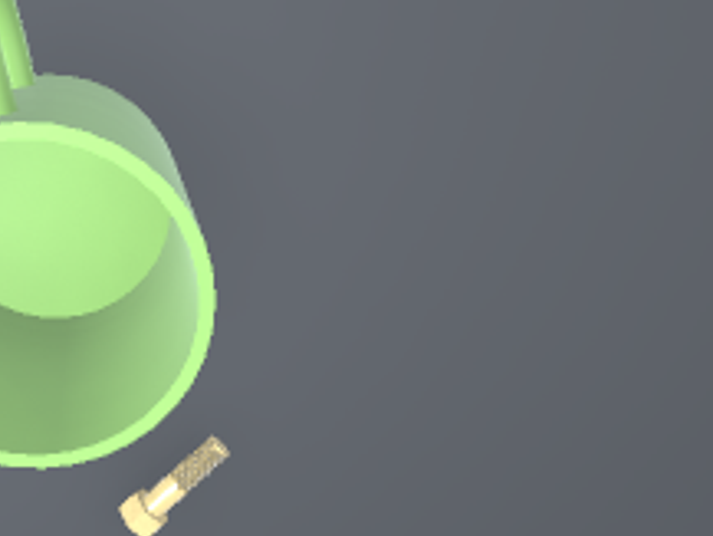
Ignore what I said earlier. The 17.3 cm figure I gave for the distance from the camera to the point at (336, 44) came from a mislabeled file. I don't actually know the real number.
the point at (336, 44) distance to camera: 23.3 cm
